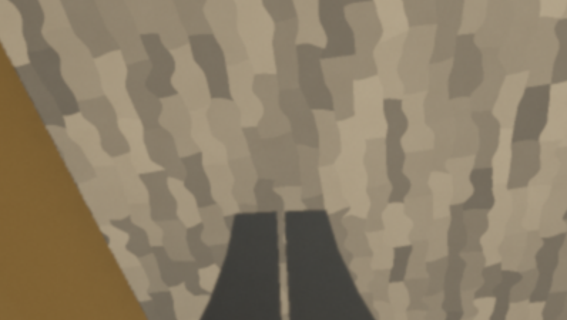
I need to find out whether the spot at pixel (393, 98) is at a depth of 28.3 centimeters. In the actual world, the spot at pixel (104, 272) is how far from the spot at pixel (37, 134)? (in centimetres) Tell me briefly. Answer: The 3D distance between the spot at pixel (104, 272) and the spot at pixel (37, 134) comes to 36.6cm.
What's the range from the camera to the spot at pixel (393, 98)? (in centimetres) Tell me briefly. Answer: The spot at pixel (393, 98) sits 44.4cm from the camera.
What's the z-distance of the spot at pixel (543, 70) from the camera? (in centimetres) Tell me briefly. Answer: Seen from the camera, the spot at pixel (543, 70) lies at a depth of 43.4cm.
